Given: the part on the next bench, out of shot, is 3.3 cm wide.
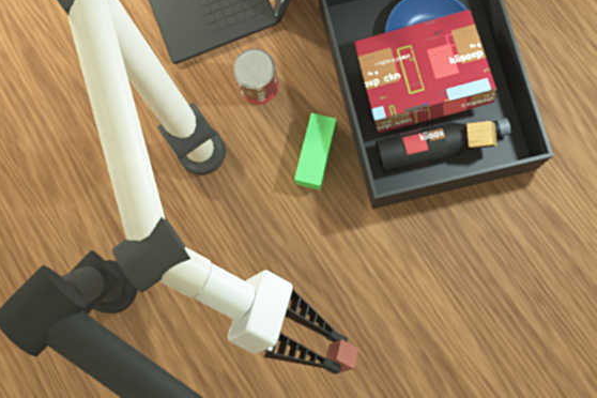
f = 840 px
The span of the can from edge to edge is 7 cm.
